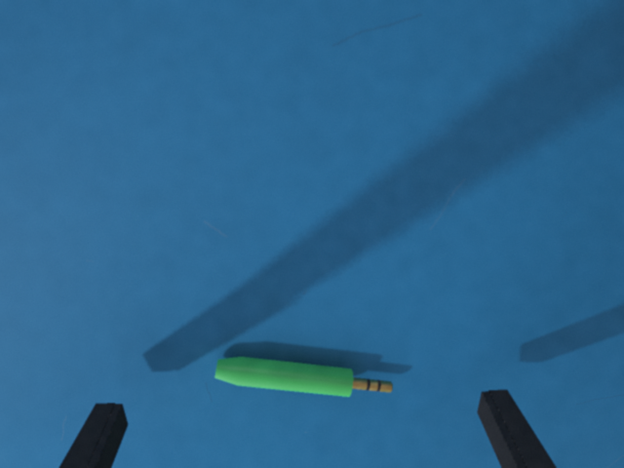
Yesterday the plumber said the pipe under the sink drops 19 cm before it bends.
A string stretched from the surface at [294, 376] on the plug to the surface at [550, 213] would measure 8.5 cm.
